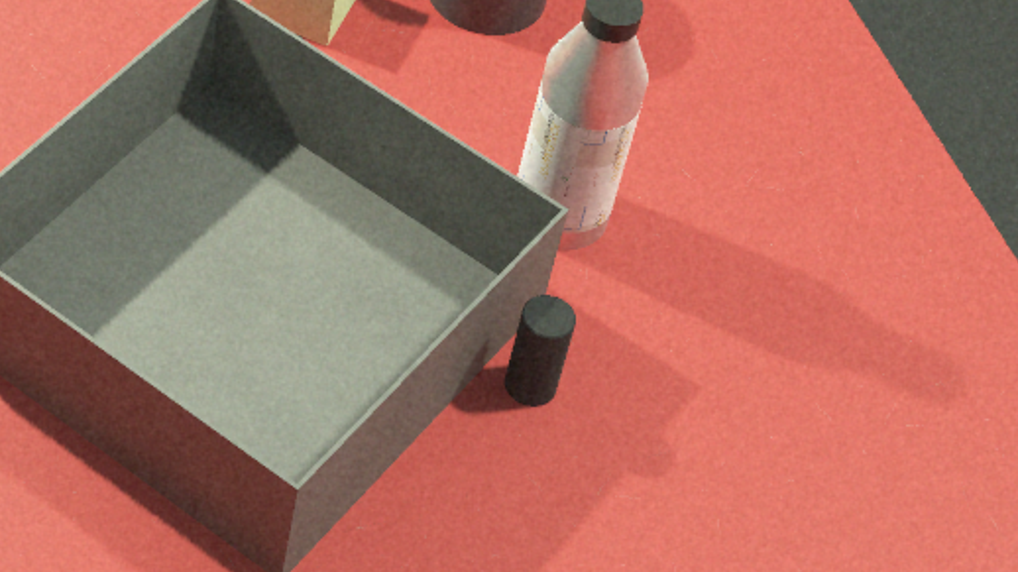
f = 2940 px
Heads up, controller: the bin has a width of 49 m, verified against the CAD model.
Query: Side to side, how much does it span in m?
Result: I think there's been a mix-up: it looks like 0.25 m, not 49 m.
